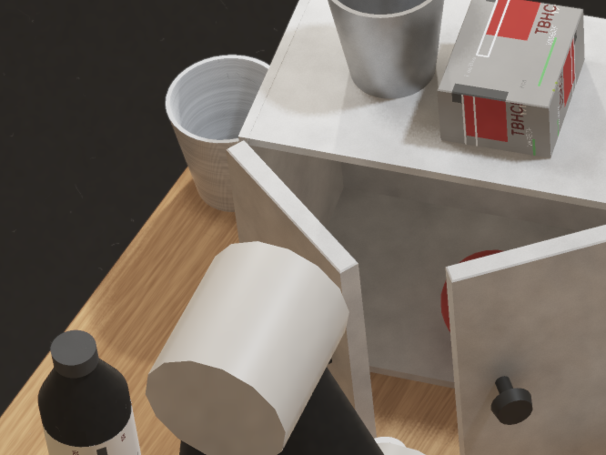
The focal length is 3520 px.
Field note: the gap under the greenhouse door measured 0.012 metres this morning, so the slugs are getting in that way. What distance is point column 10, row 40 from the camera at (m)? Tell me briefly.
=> Looks like 4 metres.
